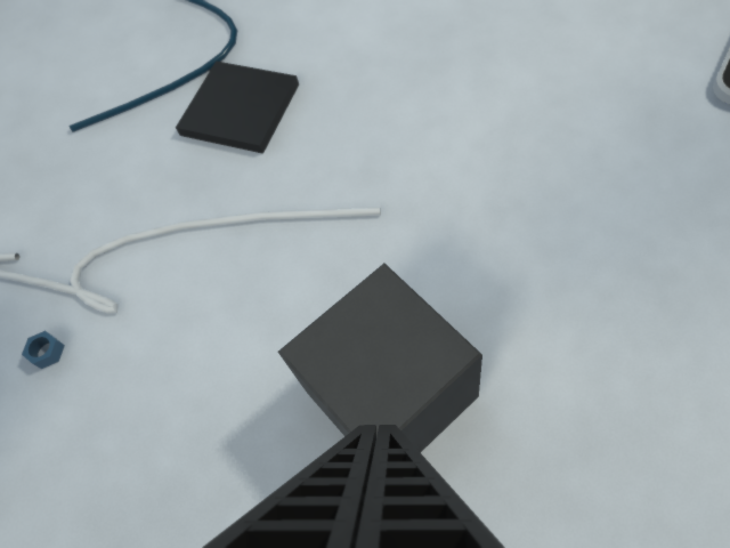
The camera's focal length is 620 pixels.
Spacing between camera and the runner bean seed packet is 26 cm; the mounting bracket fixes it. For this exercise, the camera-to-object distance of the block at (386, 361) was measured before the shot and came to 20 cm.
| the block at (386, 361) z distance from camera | 20 cm |
